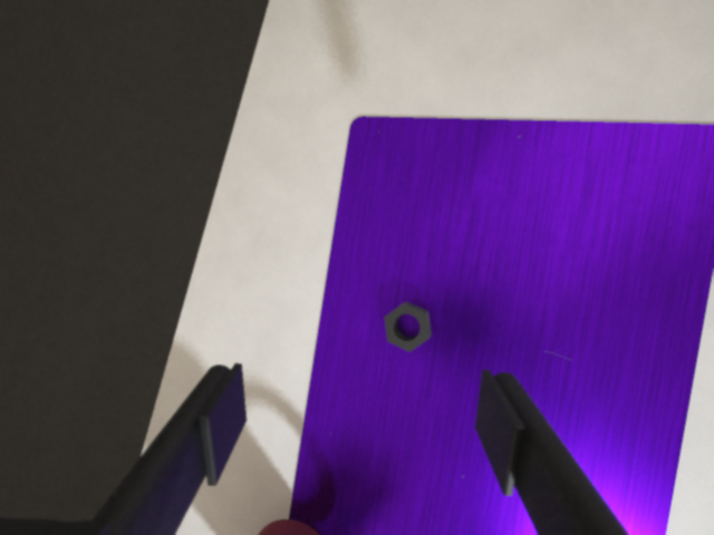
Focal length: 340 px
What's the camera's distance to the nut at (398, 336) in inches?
8.4
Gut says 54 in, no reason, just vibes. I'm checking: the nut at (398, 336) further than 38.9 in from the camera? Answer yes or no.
no
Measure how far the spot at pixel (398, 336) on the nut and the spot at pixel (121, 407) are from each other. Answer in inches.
67.5
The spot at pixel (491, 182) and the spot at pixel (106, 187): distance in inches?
71.1
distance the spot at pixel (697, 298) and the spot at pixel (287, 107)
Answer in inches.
10.8
